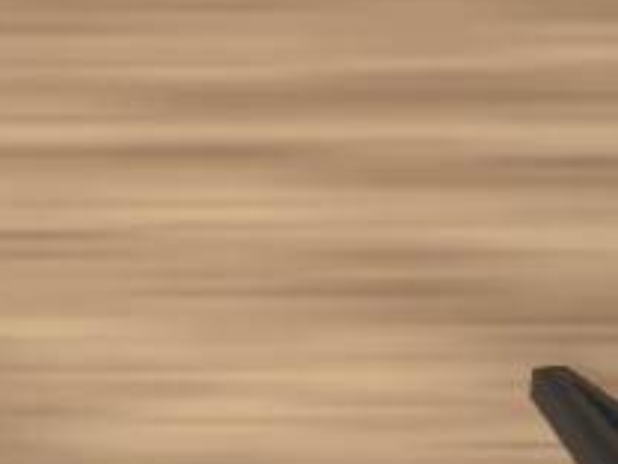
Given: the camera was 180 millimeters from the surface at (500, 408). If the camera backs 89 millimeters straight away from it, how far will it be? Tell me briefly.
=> That comes to 269 millimeters.
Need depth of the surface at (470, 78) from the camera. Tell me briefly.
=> The surface at (470, 78) is at a depth of 156 millimeters.
